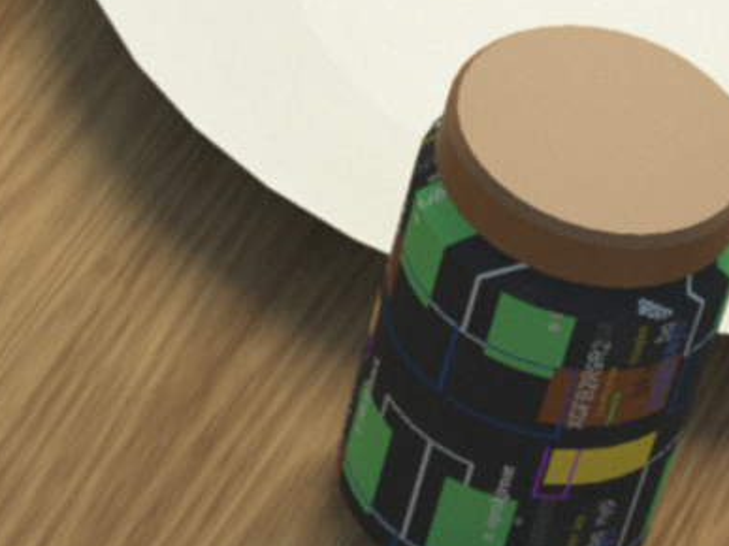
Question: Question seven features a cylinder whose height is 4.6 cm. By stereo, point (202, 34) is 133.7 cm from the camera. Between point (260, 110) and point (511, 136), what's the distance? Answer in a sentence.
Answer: The segment joining point (260, 110) and point (511, 136) has a length of 18.8 cm.

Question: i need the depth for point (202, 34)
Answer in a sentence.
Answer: The camera is separated from point (202, 34) by 133.7 cm.

